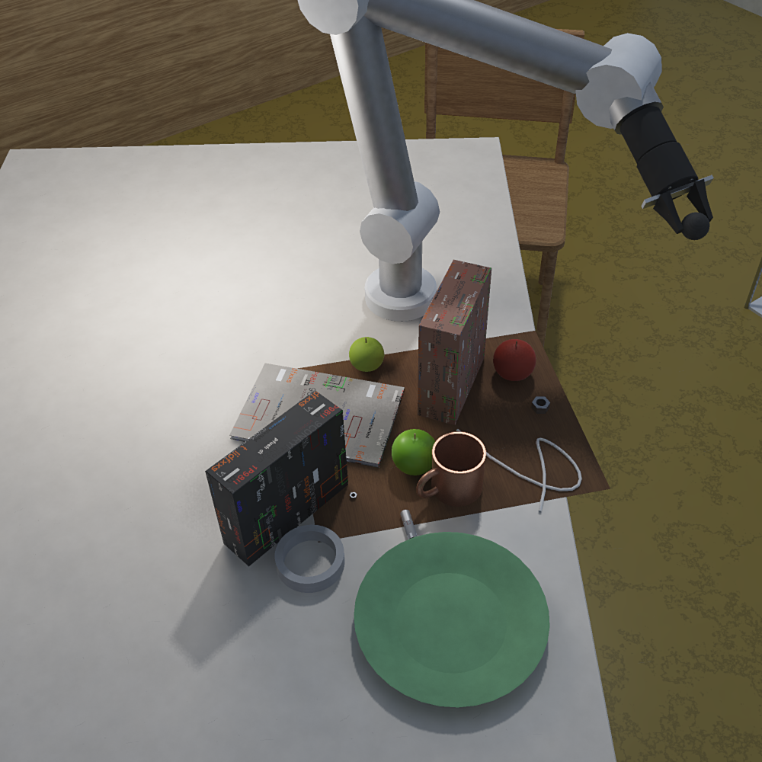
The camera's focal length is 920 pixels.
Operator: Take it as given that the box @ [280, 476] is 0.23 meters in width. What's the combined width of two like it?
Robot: 0.46 meters
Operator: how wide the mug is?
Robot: 0.08 meters
